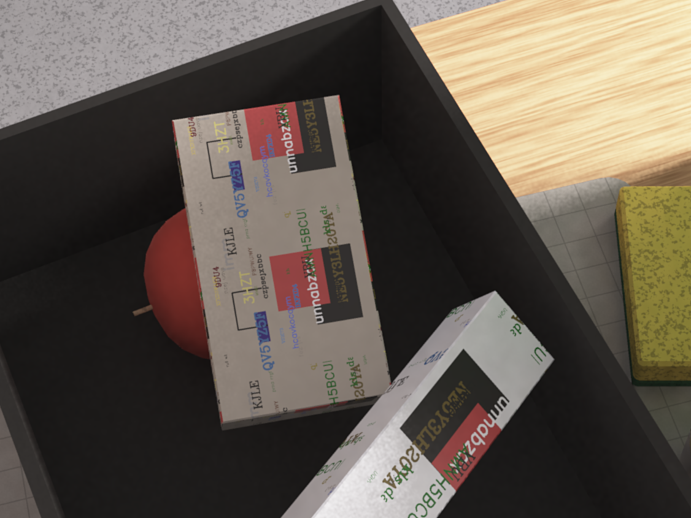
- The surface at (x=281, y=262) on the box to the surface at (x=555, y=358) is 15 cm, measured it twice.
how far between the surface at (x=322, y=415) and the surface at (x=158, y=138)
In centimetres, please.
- 17 cm.
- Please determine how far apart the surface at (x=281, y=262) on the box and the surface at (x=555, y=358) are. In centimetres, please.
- 15 cm.
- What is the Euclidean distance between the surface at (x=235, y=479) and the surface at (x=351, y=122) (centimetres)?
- 22 cm.
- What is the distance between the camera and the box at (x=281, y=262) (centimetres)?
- 71 cm.
